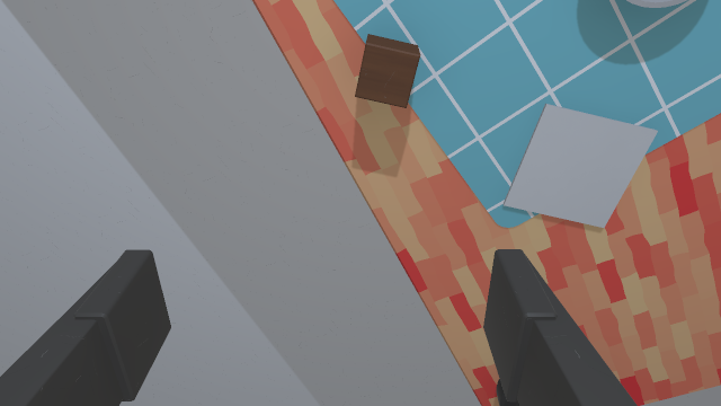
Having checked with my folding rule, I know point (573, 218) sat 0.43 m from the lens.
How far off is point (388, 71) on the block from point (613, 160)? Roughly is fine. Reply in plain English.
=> 0.21 m
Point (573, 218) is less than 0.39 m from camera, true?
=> No
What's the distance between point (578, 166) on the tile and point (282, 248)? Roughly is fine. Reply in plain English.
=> 1.06 m
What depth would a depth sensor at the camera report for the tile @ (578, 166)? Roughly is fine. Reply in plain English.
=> That's 0.41 m.
